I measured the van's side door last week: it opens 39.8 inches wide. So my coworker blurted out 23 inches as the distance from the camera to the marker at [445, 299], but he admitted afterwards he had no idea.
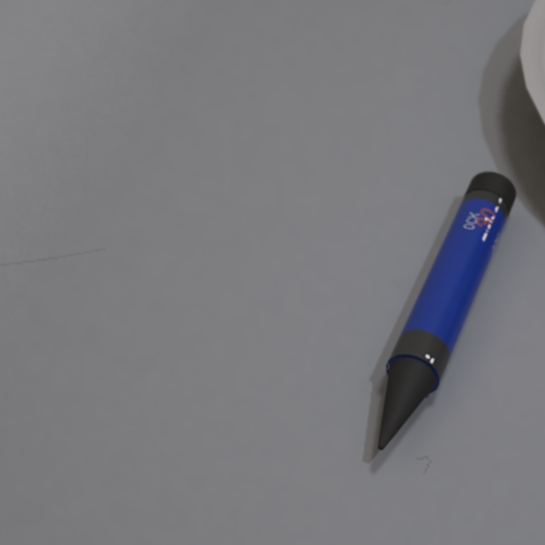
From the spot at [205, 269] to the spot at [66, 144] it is 2.9 inches.
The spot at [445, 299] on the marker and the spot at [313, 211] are 2.5 inches apart.
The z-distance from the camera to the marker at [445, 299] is 11.9 inches.
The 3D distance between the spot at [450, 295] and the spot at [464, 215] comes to 1.3 inches.
